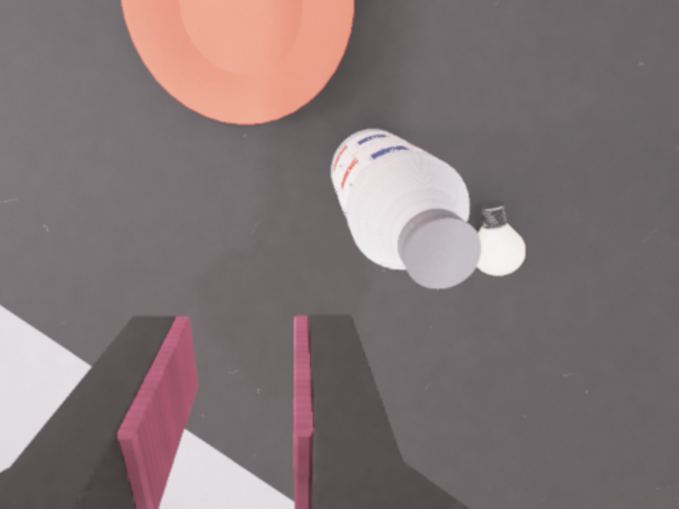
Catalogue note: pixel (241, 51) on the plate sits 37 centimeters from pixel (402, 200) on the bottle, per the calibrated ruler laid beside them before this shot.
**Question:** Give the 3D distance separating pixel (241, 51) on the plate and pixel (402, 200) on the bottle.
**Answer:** 37 centimeters.

